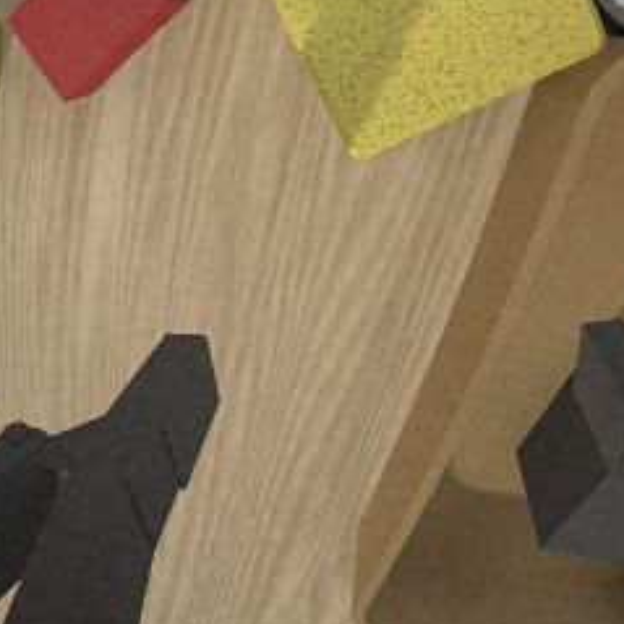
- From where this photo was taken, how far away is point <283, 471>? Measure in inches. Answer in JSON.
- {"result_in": 7.8}
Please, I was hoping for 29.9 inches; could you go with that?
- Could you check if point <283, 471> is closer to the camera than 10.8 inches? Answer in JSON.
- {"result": true}
